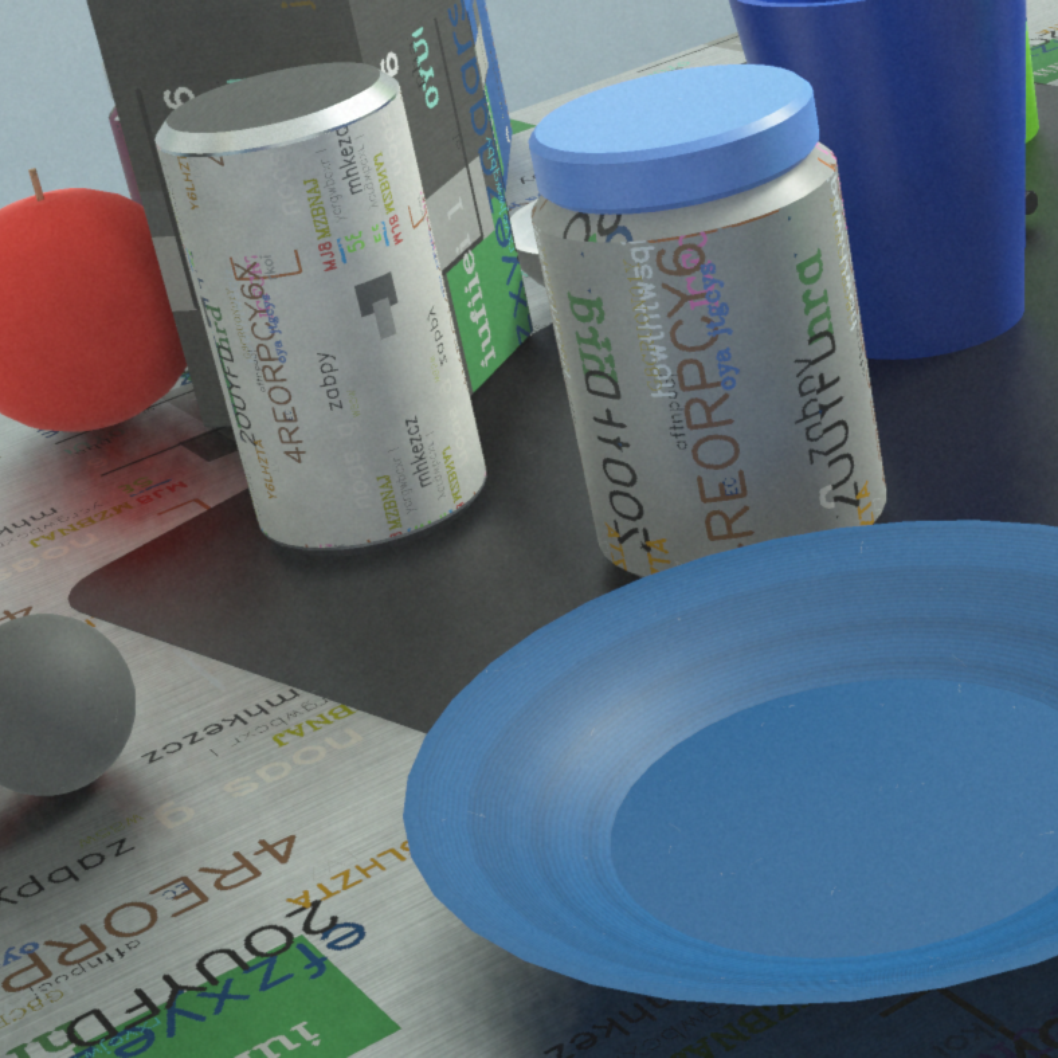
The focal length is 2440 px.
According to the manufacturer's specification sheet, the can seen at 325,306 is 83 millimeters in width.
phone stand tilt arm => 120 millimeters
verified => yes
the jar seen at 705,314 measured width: 94 millimeters.
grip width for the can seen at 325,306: 83 millimeters.
